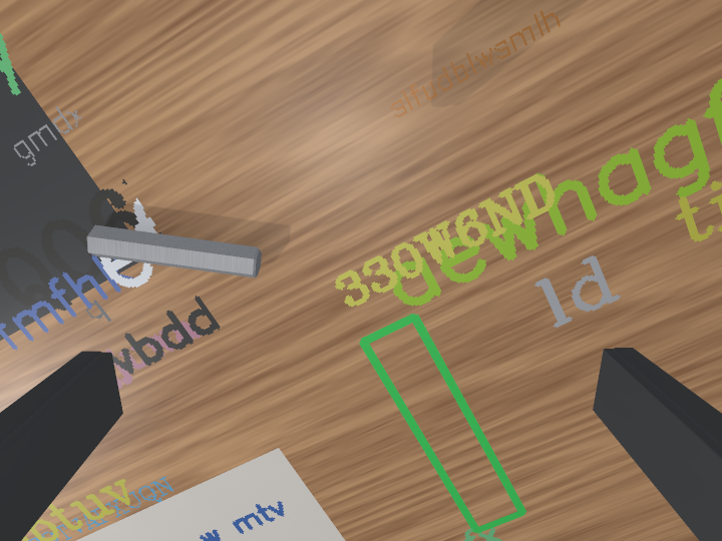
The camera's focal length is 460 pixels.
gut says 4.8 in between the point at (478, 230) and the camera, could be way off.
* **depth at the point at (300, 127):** 5.2 in.
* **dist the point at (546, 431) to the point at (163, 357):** 5.3 in.
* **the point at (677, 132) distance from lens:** 5.2 in.
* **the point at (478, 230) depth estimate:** 5.6 in.
